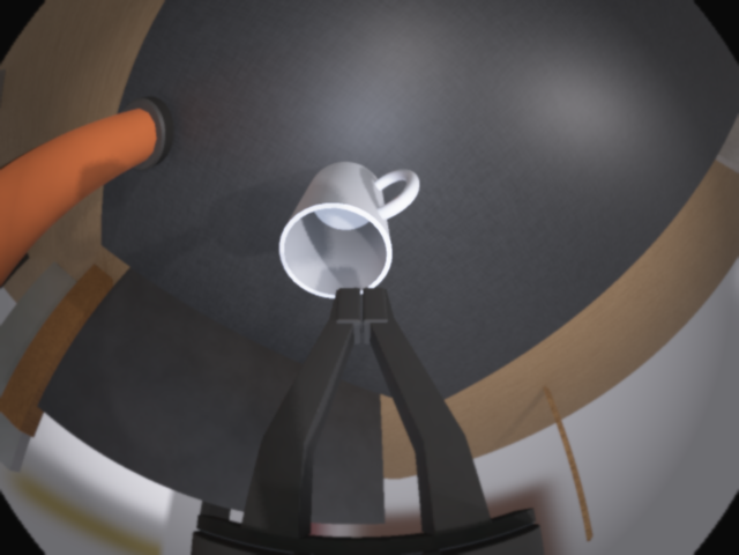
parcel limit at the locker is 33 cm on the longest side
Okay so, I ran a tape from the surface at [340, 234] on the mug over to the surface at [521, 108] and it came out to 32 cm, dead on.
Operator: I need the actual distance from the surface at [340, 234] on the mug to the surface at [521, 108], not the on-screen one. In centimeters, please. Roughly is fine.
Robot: 32
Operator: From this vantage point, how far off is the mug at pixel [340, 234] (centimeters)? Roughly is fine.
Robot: 37
